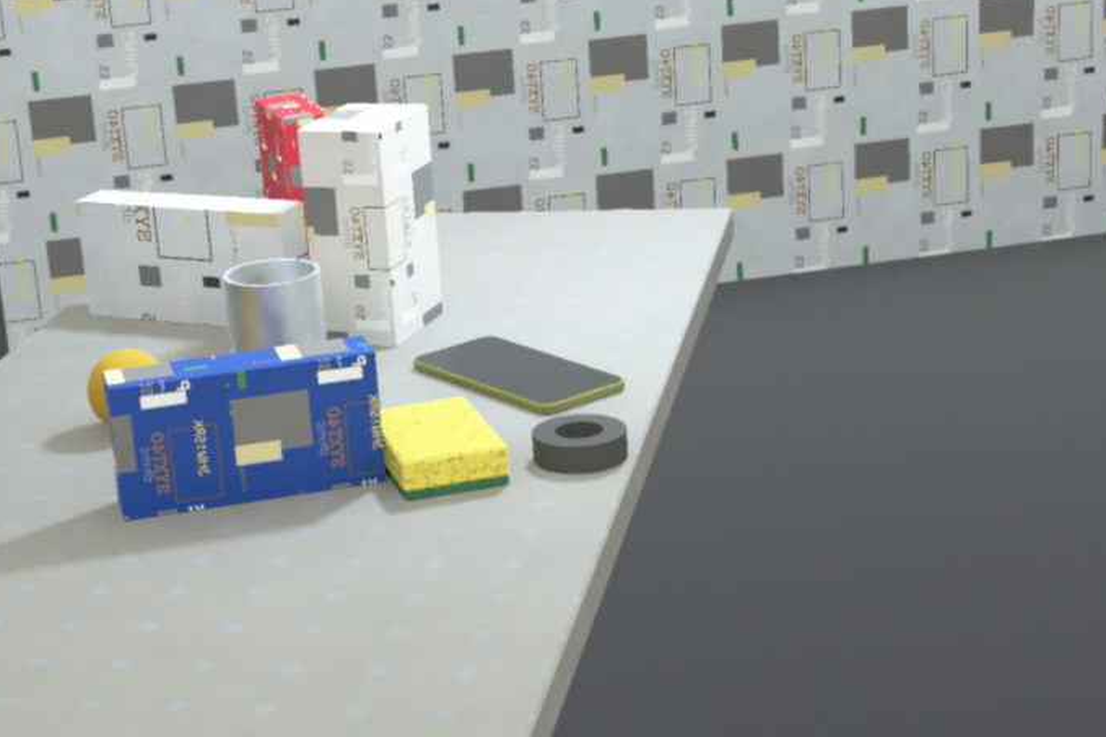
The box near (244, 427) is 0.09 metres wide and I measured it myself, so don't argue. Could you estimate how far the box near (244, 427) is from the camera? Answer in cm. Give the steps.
True size = 9.0 cm, as given
Opposite edges: (236, 354), (256, 499)
Size in the image = sqrt((256 - 236)**2 + (499 - 354)**2) = 146 px
Focal length ~ 2320 px
Depth = focal length * true size / size in the image = 2320 * 9.0 / 146 = 143.0 cm
